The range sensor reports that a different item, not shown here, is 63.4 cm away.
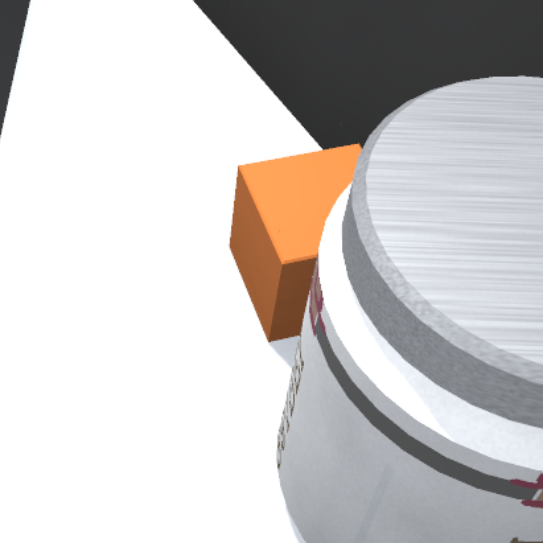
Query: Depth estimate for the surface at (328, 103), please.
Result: 29.5 cm
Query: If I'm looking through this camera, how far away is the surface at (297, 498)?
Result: 21.6 cm
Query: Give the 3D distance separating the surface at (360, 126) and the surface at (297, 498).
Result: 11.5 cm
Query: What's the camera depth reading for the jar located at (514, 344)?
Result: 14.8 cm
